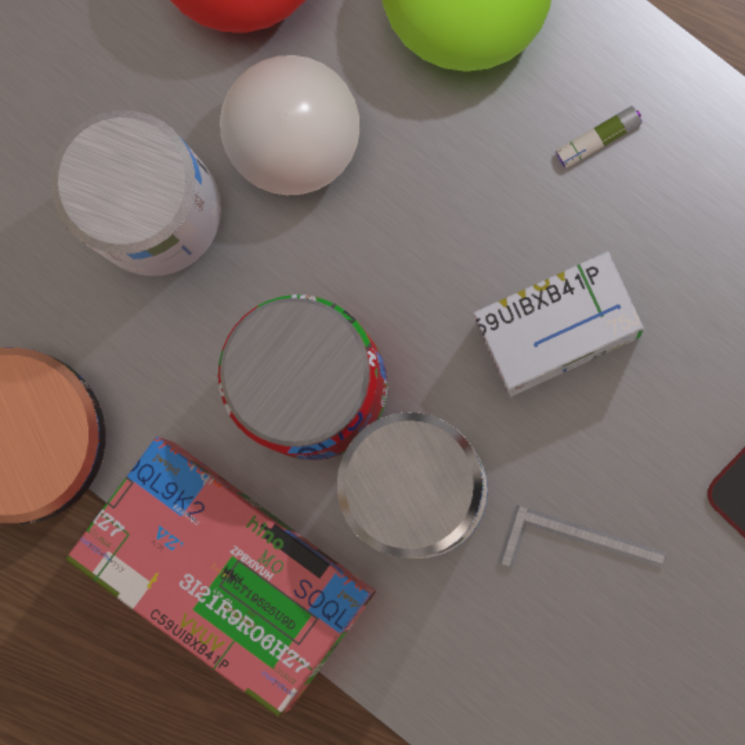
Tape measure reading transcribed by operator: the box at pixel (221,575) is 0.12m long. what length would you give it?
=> According to the information above, 0.12m.
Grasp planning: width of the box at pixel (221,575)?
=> 0.07m wide.
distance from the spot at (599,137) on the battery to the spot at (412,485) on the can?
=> 0.21m
